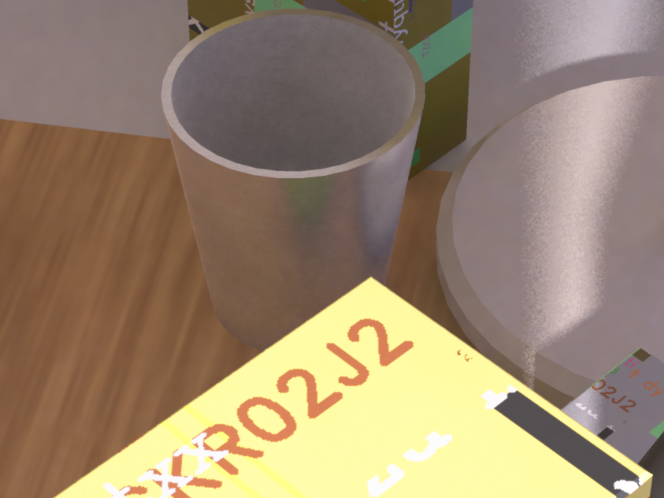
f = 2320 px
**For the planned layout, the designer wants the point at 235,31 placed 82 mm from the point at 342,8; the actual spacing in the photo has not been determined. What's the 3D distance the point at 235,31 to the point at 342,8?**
About 50 mm, straight-line.

